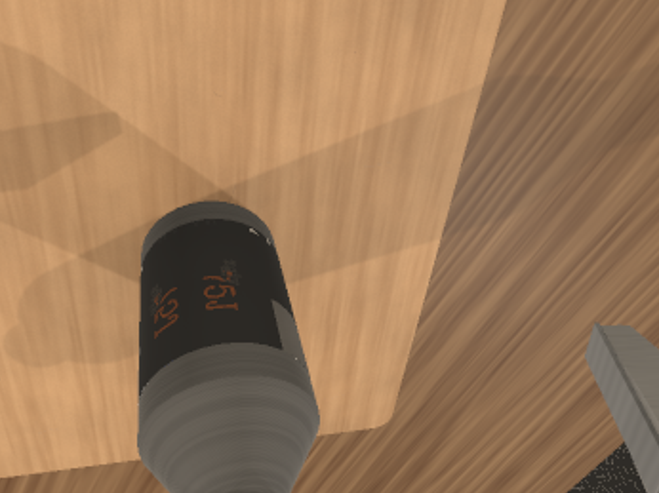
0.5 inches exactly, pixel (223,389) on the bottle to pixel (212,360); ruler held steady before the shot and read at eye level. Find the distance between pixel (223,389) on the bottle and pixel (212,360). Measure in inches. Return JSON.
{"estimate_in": 0.5}
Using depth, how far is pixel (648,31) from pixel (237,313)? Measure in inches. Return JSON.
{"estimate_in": 9.6}
